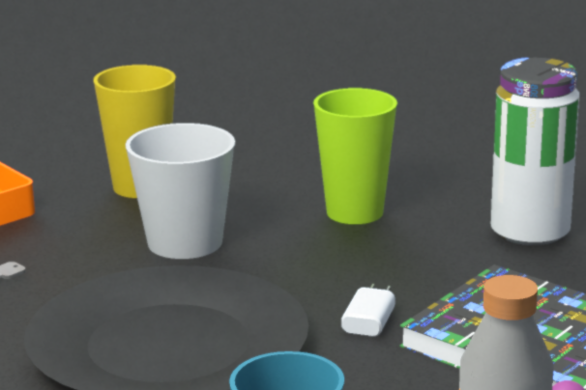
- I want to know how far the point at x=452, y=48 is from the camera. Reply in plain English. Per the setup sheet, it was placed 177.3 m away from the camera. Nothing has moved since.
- About 177.3 cm, going by the photo. Is 177.3 m a typo?
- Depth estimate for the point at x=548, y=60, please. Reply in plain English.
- I'd estimate 128.8 cm.
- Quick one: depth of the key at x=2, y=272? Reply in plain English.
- The depth is 126.1 cm.
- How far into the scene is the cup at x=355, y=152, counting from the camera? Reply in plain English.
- About 131 cm.
